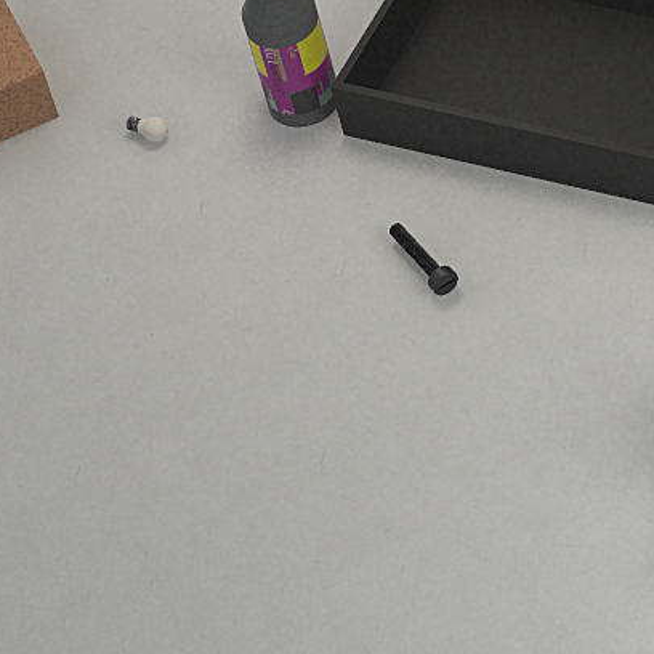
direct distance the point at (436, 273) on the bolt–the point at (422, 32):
0.29 m.
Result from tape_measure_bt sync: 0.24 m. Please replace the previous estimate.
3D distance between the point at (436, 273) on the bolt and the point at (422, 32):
0.24 m.
